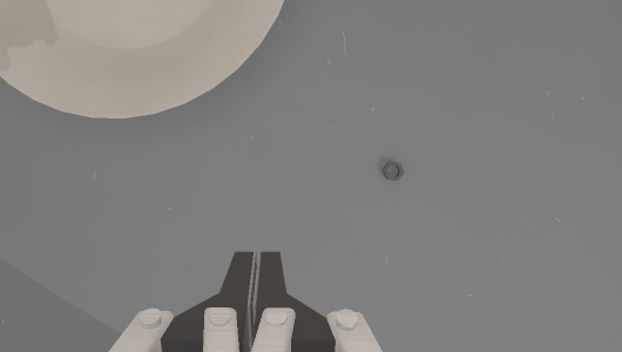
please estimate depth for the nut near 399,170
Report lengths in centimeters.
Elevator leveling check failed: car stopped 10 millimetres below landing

33.8 cm

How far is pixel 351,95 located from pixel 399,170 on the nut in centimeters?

6.4 cm

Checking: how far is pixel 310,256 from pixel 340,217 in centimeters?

3.5 cm

